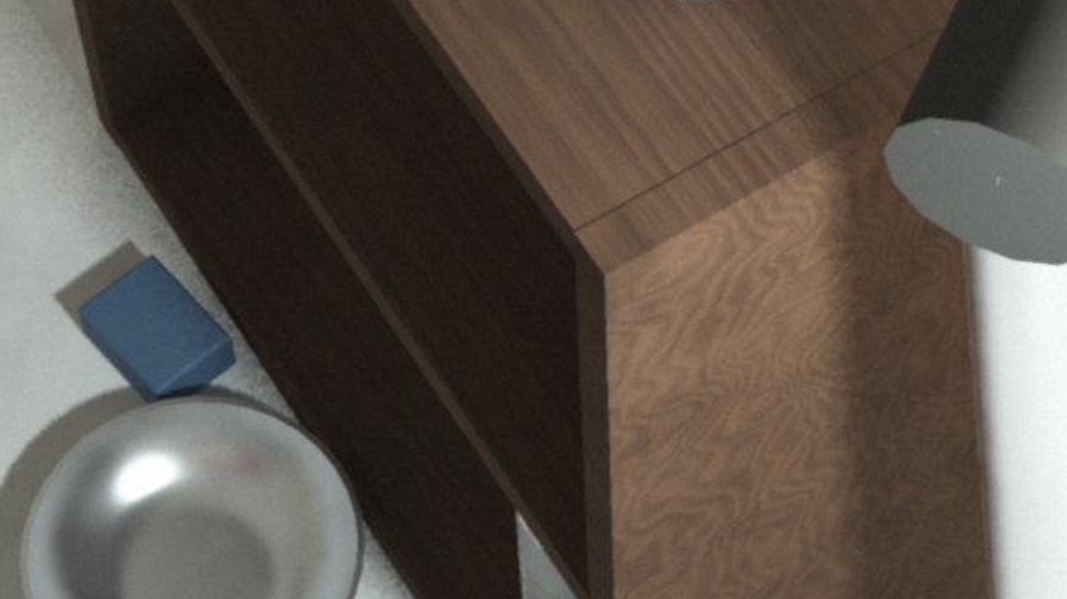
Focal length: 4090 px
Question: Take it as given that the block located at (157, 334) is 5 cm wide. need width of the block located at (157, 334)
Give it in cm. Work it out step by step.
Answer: Actual span ~ 5.0 cm (from the question)
No estimate is needed, so the answer is 5.0 cm.
